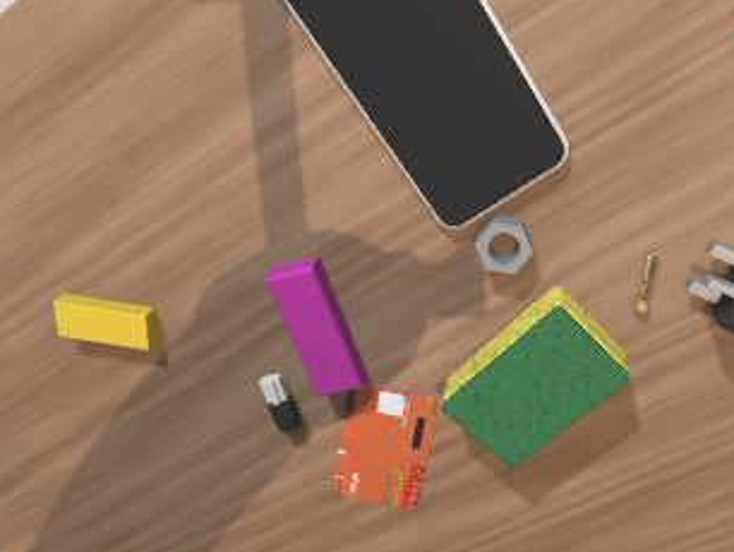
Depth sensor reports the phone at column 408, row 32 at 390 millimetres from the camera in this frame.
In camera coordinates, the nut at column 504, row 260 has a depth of 422 millimetres.
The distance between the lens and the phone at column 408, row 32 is 390 millimetres.
